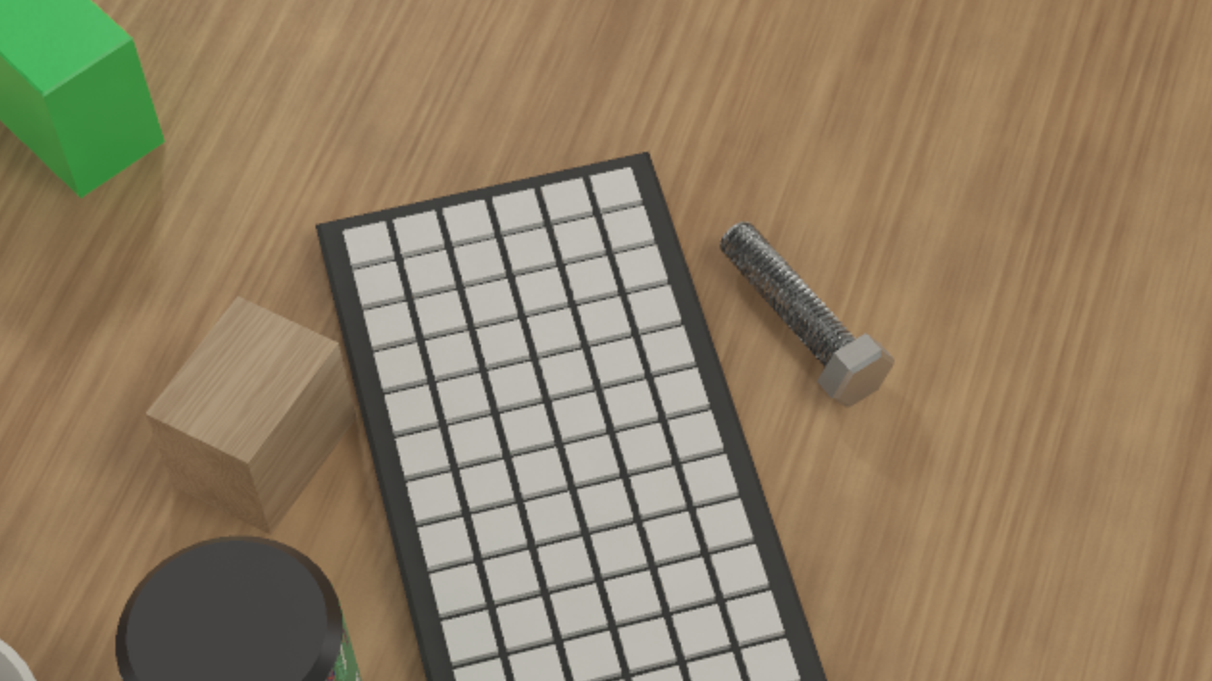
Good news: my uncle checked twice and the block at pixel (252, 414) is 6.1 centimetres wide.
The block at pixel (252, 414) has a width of 6.1 centimetres.
